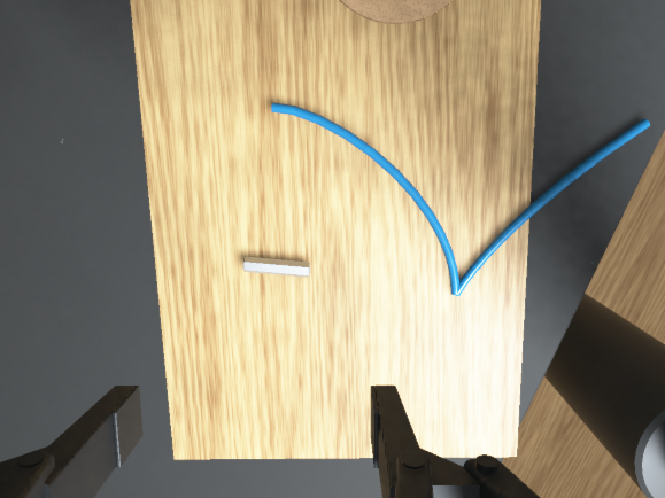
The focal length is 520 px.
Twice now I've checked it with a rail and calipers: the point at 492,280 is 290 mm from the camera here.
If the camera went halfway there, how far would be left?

145 mm

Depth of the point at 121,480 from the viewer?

about 320 mm

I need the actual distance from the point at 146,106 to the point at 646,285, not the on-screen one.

about 1090 mm

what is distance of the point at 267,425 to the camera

about 311 mm

